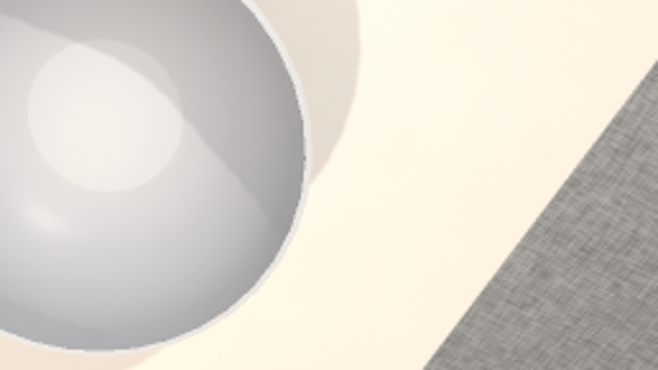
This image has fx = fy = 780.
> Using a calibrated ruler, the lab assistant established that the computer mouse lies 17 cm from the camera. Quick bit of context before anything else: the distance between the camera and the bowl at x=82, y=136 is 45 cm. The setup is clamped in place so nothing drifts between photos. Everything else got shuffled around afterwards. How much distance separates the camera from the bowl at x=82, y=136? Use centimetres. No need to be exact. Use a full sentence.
The bowl at x=82, y=136 is at a depth of 45 cm.
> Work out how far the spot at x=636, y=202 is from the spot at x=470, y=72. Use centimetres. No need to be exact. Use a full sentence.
From the spot at x=636, y=202 to the spot at x=470, y=72 it is 140 cm.
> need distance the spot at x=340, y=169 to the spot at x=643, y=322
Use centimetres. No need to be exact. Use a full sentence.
A string stretched from the spot at x=340, y=169 to the spot at x=643, y=322 would measure 157 cm.
